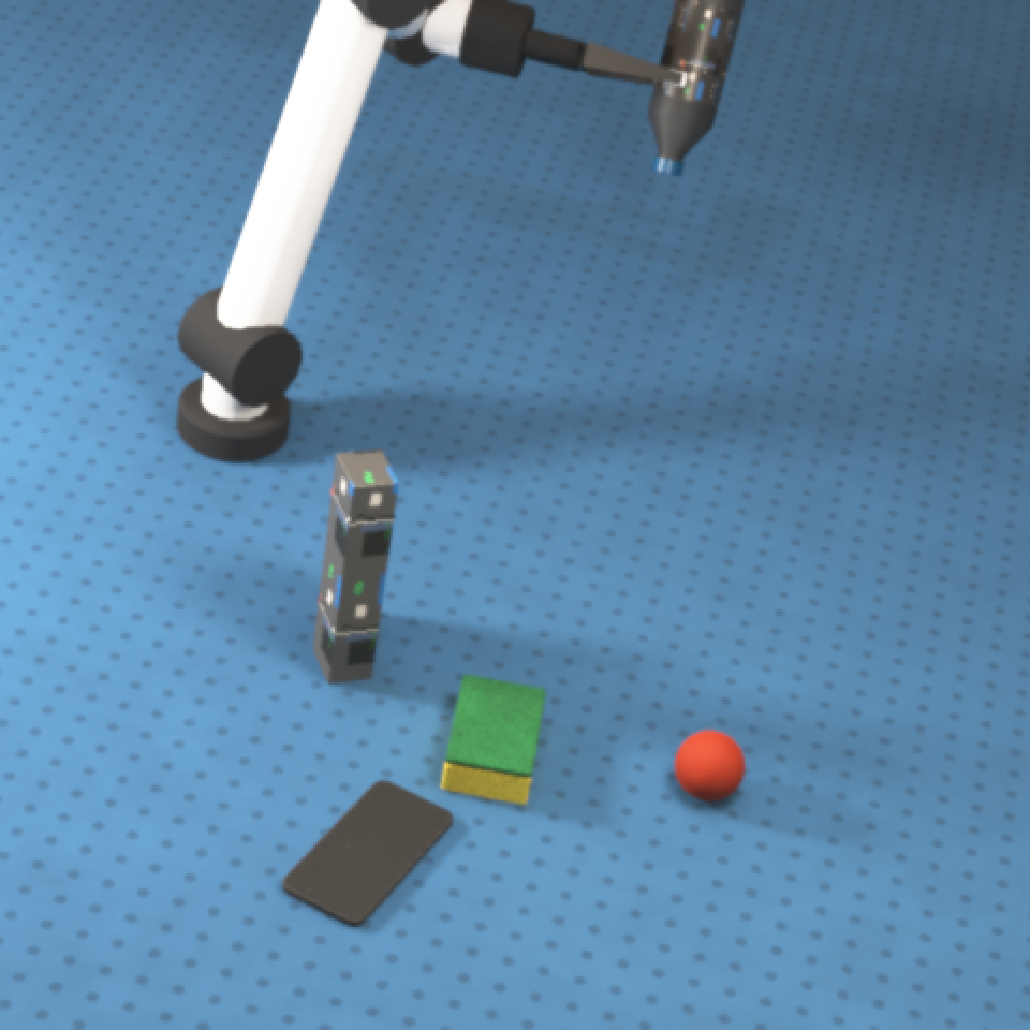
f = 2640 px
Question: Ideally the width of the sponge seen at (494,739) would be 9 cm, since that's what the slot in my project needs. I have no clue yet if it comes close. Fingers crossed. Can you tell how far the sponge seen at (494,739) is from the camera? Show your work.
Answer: Physical size ~ 6.9 cm
Edge pixels: (450, 731), (535, 746)
Apparent size = sqrt((535 - 450)**2 + (746 - 731)**2) = 86 px
Distance from the camera = focal length * physical size / apparent size = 2640 * 6.9 / 86 = 211.8 cm
